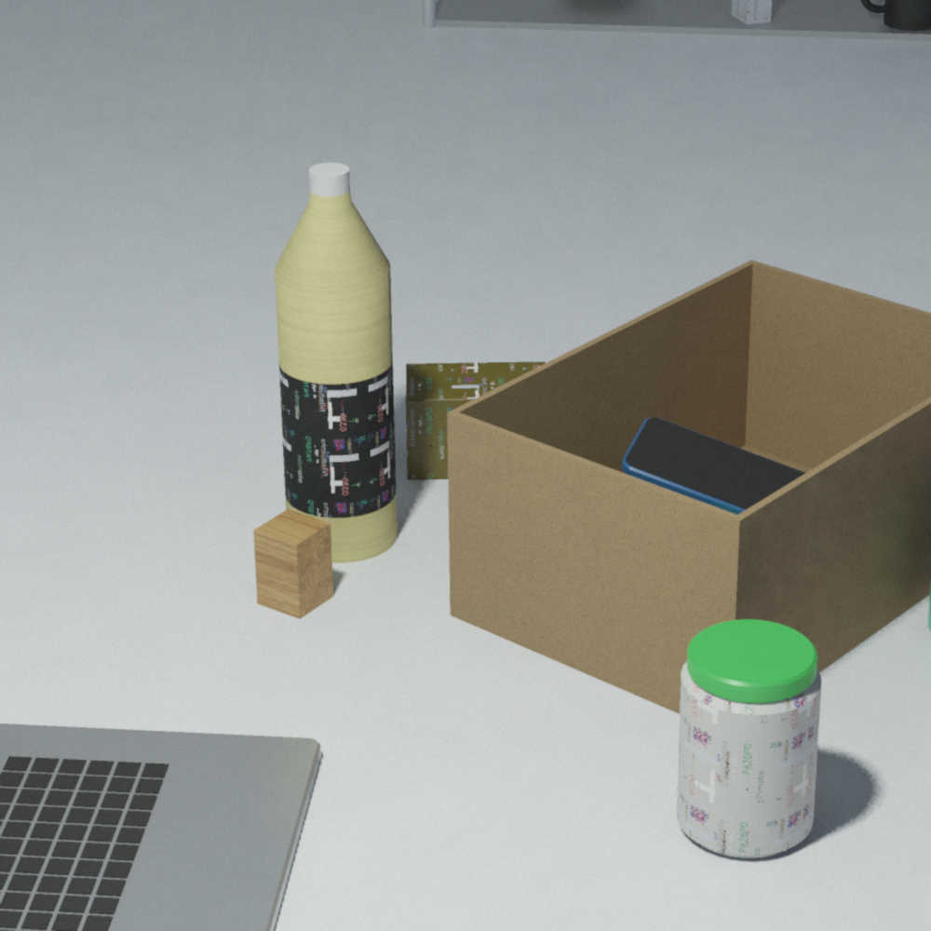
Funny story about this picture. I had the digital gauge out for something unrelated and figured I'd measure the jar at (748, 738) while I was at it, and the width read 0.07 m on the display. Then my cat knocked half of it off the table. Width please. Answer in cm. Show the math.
Physical size = 7.0 cm (given)
So the width is 7.0 cm.
